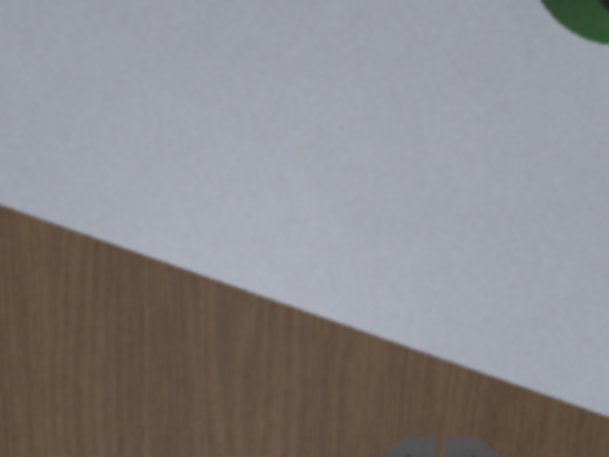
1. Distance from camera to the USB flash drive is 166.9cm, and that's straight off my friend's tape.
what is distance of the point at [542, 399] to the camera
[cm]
40.8
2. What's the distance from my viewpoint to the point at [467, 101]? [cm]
36.6
